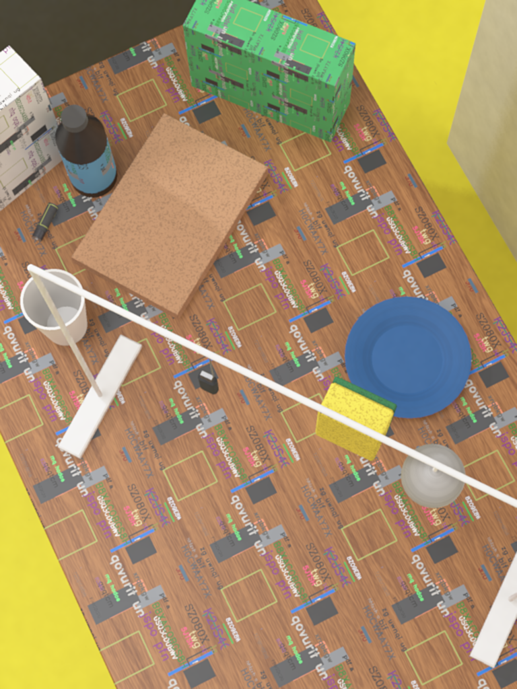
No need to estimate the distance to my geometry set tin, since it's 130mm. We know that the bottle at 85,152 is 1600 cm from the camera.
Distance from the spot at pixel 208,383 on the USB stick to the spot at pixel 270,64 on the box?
525mm
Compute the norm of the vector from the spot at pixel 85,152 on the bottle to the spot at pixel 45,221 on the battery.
140mm
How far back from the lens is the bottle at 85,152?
About 1615mm, going by the photo. Is 1600 cm a typo?
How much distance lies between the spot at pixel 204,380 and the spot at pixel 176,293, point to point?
429mm
